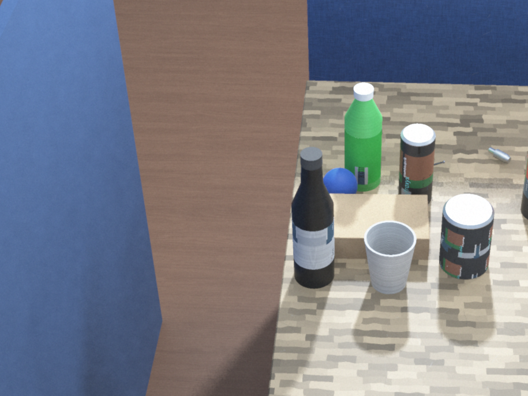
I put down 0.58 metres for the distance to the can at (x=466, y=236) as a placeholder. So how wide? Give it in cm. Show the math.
Depth ≈ 165.6 cm
Edge pixels: (441, 234), (491, 239)
Apparent span = √((491 − 441)² + (239 − 234)²) = 50 px
Focal length ≈ 1150 px
True span = depth × apparent span / focal length = 165.6 × 50 / 1150 = 7.2 cm
